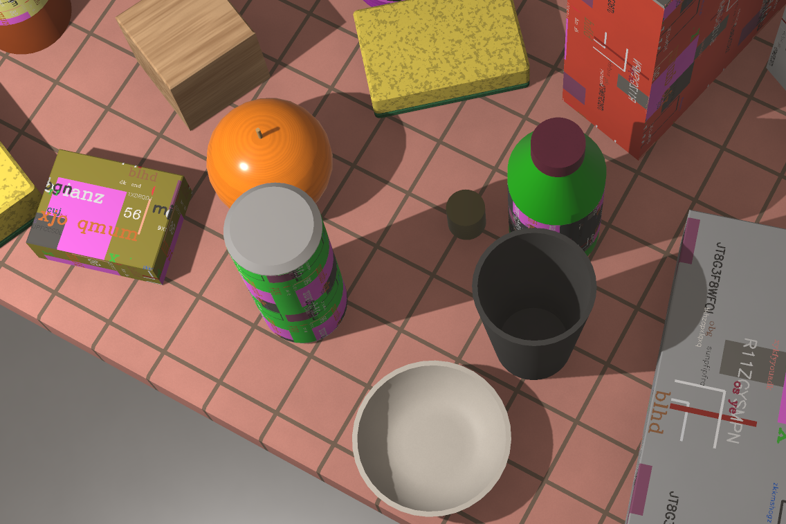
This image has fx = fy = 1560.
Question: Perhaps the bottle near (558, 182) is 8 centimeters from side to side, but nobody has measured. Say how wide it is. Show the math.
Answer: Distance ≈ 87.5 cm
Edge pixels: (507, 177), (604, 190)
Apparent size = √((604 − 507)² + (190 − 177)²) = 98 px
True size = distance × apparent size / focal length = 87.5 × 98 / 1560 = 5.5 cm
